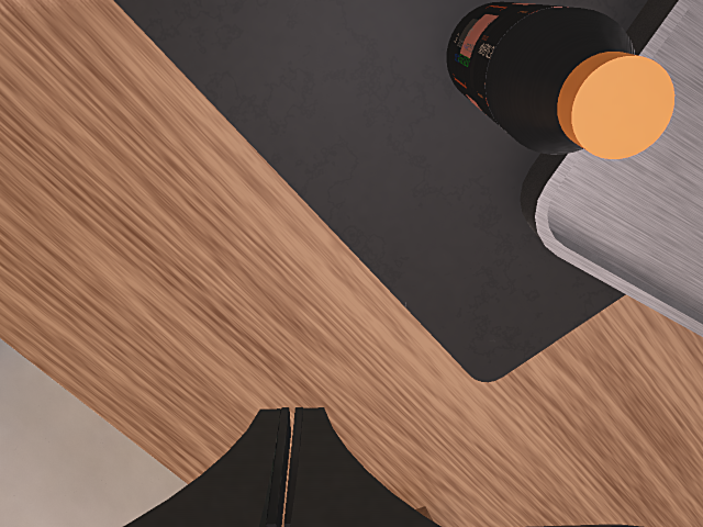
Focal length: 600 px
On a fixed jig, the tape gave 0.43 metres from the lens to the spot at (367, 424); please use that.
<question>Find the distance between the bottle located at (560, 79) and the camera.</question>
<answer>0.193 metres.</answer>
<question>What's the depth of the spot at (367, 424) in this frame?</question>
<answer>0.43 metres.</answer>
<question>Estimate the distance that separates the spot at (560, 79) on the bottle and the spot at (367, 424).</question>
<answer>0.299 metres.</answer>
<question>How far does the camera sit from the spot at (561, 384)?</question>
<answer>0.418 metres.</answer>
